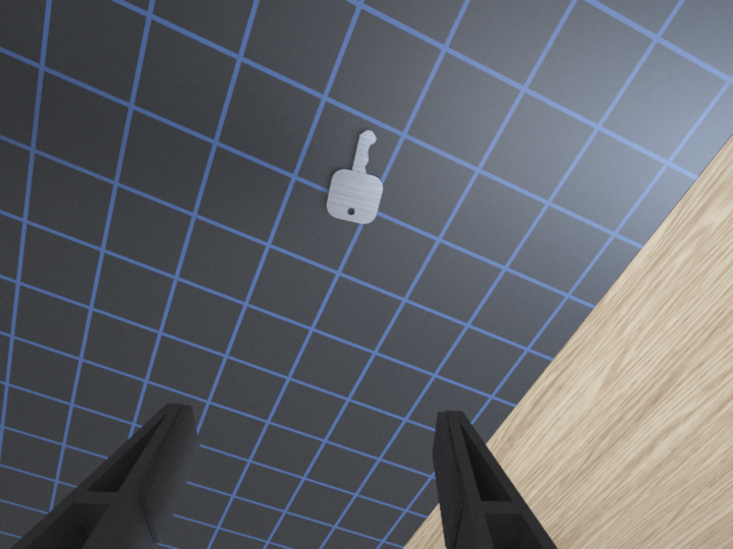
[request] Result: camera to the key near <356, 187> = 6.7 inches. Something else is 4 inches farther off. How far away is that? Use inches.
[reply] 10.7 inches.
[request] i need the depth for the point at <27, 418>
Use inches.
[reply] 9 inches.
